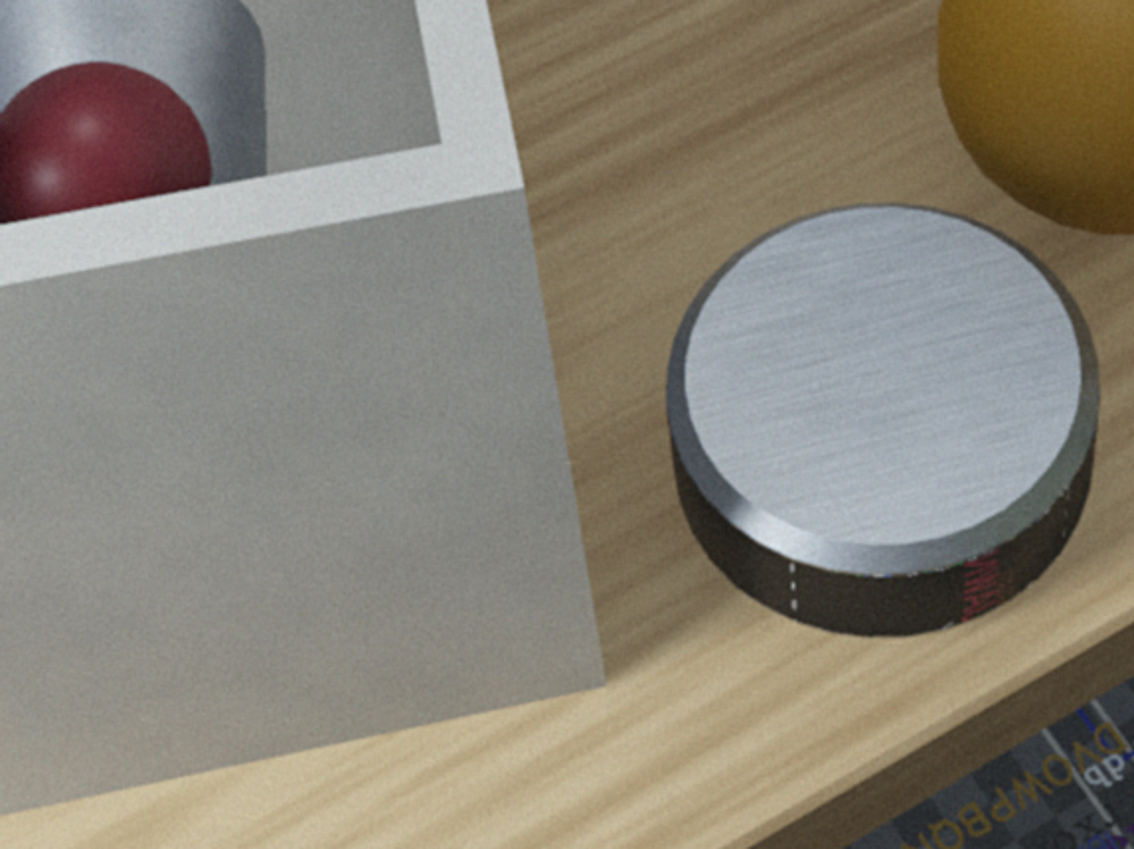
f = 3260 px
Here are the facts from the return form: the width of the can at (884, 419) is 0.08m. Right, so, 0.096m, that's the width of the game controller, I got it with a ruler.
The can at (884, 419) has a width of 0.08m.
